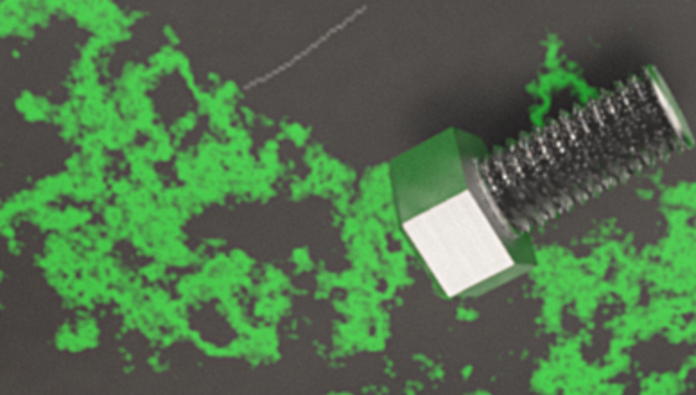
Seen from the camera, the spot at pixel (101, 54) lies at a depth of 26 cm.
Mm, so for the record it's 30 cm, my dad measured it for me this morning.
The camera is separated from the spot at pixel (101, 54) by 30 cm.
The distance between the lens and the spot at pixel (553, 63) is 28 cm.
